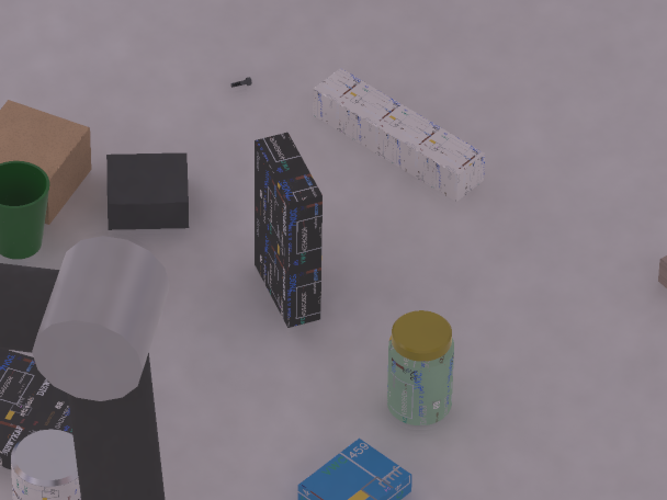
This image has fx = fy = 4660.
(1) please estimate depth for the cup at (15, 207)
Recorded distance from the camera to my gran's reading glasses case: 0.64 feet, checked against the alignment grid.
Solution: Approx. 15.4 feet.
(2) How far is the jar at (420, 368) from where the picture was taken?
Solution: Approx. 14.8 feet.
